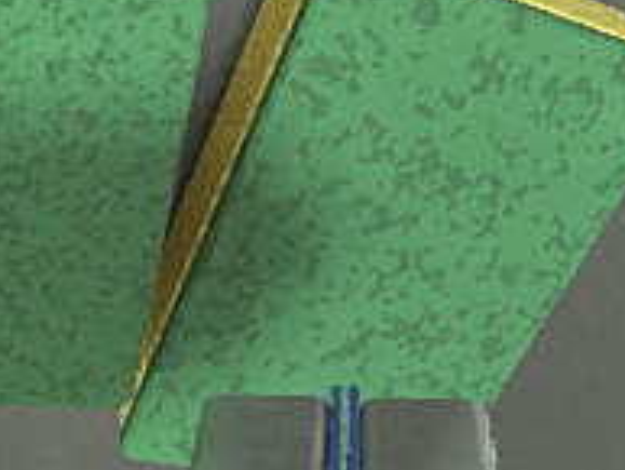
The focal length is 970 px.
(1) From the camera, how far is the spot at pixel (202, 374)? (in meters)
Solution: 0.194
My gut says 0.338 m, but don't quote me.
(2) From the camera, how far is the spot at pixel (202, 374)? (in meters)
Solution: 0.194
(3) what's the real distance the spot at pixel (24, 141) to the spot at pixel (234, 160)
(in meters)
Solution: 0.039
